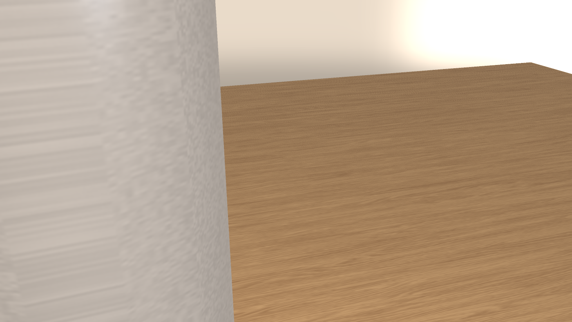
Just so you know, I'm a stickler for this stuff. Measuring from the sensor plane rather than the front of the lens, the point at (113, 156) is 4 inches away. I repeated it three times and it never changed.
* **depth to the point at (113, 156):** 4 inches
